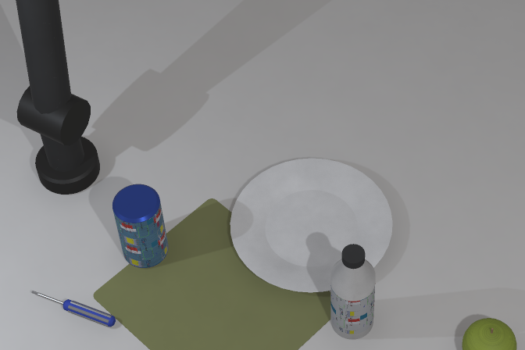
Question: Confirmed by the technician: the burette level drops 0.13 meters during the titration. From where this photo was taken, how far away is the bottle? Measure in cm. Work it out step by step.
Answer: Physical span ~ 5.8 cm
Opposite edges: (330, 291), (374, 291)
Apparent span = 374 - 330 = 44 px
Focal length ~ 1270 px
Depth = focal length * physical span / apparent span = 1270 * 5.8 / 44 = 167.4 cm
